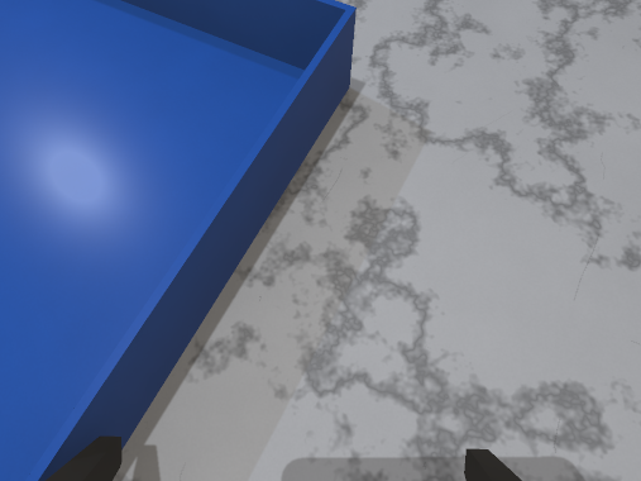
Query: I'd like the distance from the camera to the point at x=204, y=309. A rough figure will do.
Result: Roughly 6 inches.
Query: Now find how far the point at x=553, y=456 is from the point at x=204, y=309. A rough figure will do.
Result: Roughly 4 inches.
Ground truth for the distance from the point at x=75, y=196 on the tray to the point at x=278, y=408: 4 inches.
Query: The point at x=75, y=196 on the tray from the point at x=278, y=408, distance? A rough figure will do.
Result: 4 inches.
